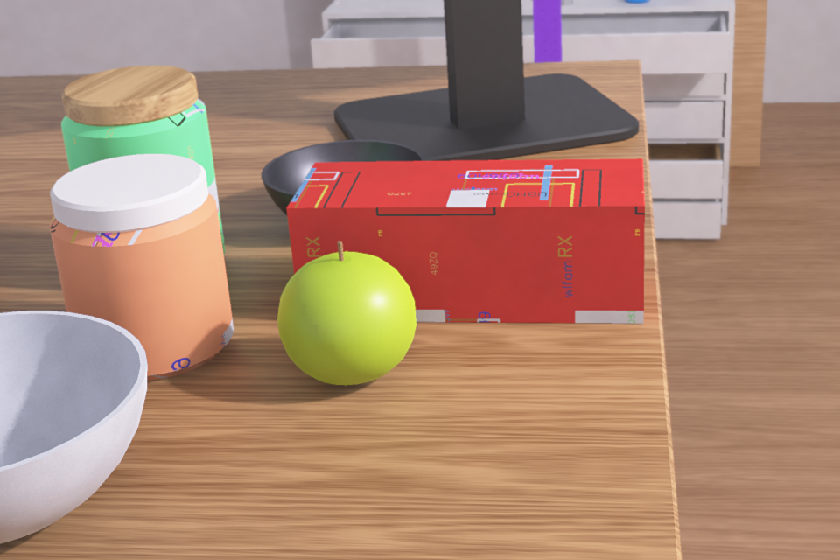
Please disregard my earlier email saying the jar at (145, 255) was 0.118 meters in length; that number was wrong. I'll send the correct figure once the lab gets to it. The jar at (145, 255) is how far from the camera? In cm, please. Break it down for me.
Actual size: about 12.5 cm
Edges: (123, 157), (160, 378)
Apparent size = sqrt((160 - 123)^2 + (378 - 157)^2) = 224 px
Focal length: about 1310 px
Distance from the camera = focal length * actual size / apparent size = 1310 * 12.5 / 224 = 73.1 cm
